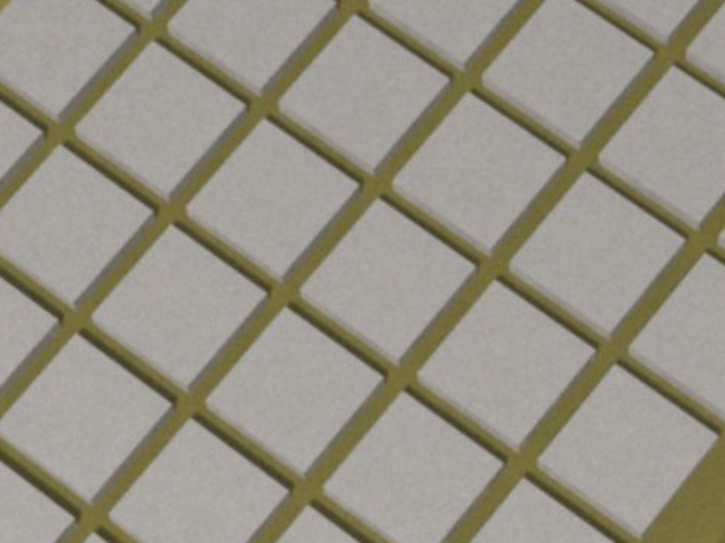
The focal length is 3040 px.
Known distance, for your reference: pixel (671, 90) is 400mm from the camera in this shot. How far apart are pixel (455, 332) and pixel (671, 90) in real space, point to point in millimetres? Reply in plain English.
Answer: It comes to 44mm.
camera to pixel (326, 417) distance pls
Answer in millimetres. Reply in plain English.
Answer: That's 385mm.
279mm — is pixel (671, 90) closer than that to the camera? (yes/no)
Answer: no
